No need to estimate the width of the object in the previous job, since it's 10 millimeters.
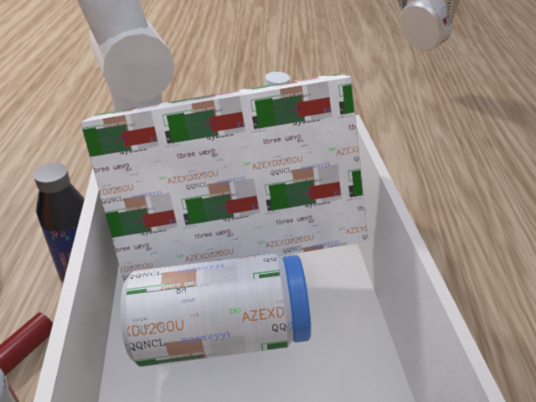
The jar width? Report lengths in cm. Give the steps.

Distance ≈ 39.8 cm
Edges: (208, 262), (220, 356)
Size in the image = √((220 - 208)² + (356 - 262)²) = 95 px
Focal length ≈ 490 px
Actual size = distance × size in the image / focal length = 39.8 × 95 / 490 = 7.7 cm
